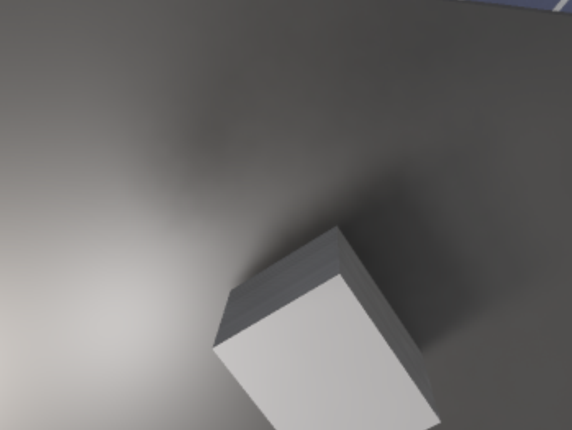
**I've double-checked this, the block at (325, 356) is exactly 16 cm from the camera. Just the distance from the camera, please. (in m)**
0.16 m

